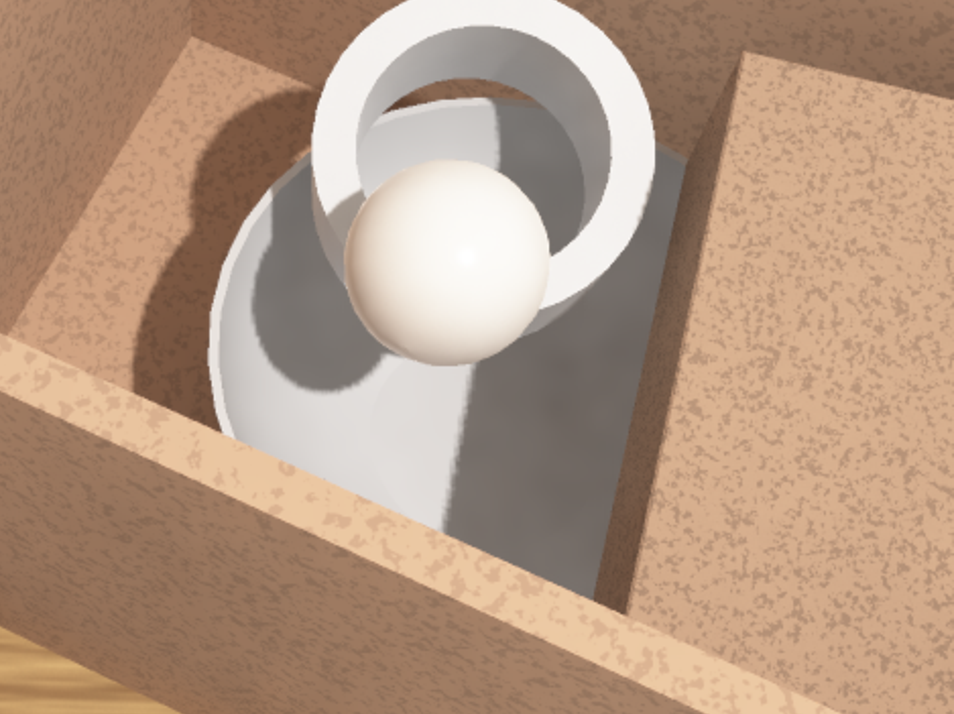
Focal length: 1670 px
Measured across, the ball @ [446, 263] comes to 55 mm.
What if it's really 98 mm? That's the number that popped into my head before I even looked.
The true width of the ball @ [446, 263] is 55 mm.
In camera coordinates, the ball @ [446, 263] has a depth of 432 mm.
